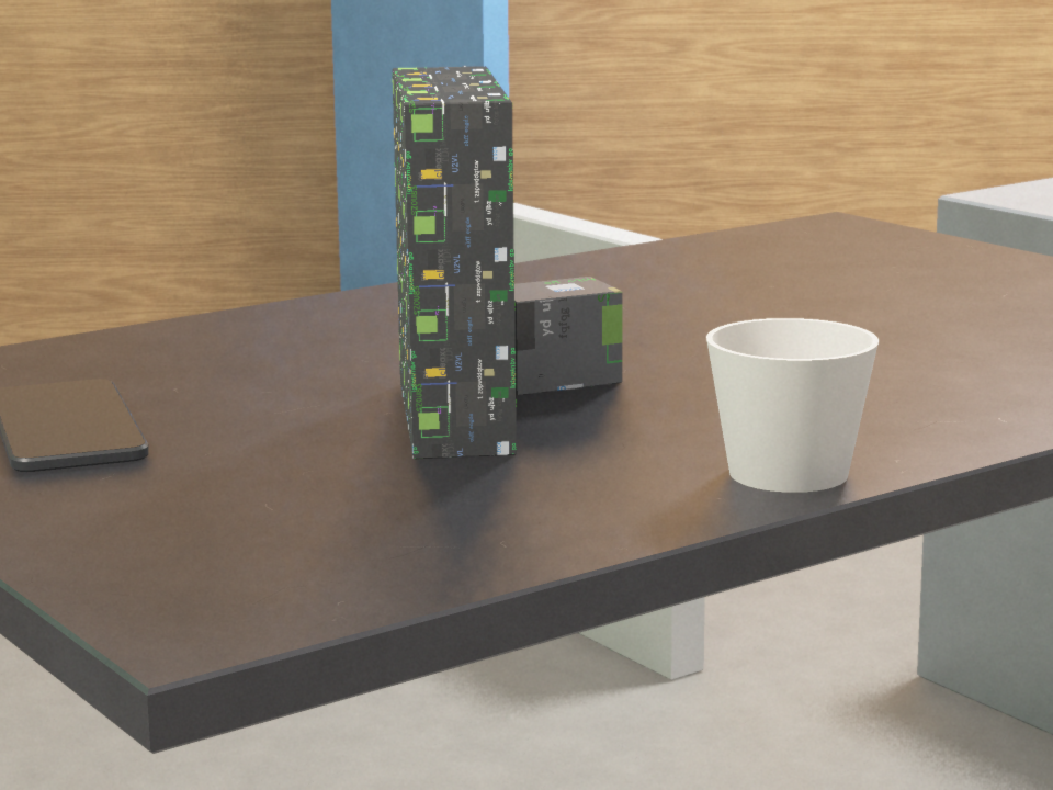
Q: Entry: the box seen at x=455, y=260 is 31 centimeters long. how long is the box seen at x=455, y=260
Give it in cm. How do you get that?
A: Real span: about 31.0 cm, as given
No estimate is needed, so the answer is 31.0 cm.
